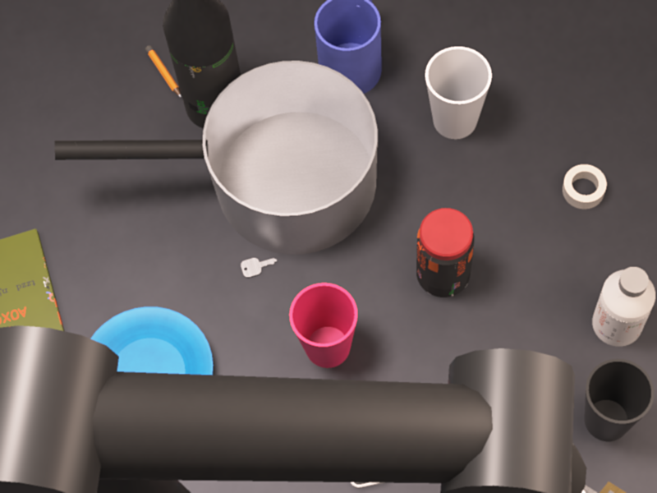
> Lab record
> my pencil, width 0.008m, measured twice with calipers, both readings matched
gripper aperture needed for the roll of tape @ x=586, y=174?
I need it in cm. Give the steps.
Depth ≈ 169.6 cm
Edge pixels: (562, 186), (605, 186)
Apparent span = 605 - 562 = 43 px
Focal length ≈ 1430 px
Physical span = depth × apparent span / focal length = 169.6 × 43 / 1430 = 5.1 cm
